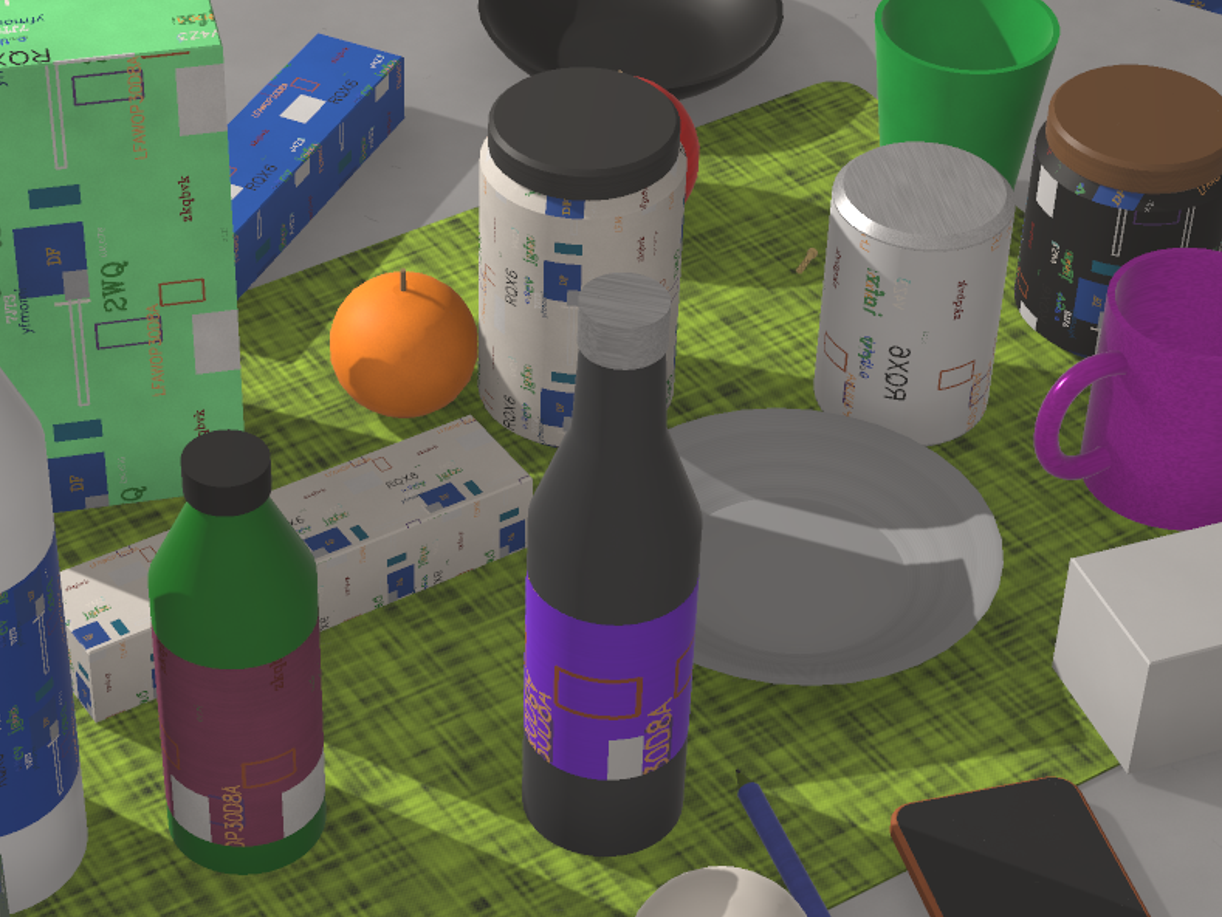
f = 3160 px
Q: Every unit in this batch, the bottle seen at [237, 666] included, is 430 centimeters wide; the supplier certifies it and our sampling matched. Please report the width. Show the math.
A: 430 centimeters can't be right, so I'll go by the picture.
Depth ≈ 109.0 cm
Edge pixels: (154, 655), (319, 648)
Span in the image = √((319 − 154)² + (655 − 648)²) = 165 px
Real span = depth × span in the image / focal length = 109.0 × 165 / 3160 = 5.7 cm
